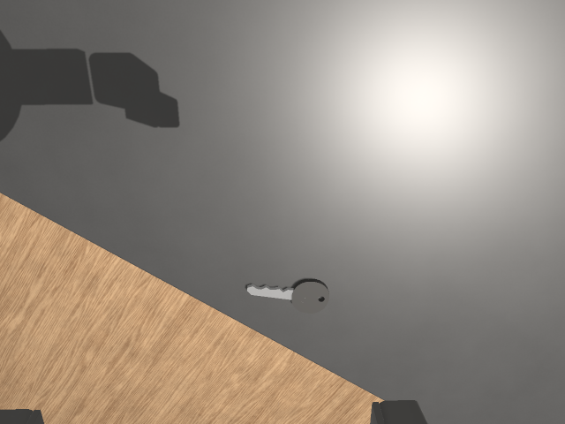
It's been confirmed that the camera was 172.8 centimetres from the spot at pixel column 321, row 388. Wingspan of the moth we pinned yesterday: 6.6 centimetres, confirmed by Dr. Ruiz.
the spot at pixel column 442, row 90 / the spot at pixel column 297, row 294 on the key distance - 16.7 centimetres
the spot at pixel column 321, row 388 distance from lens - 172.8 centimetres
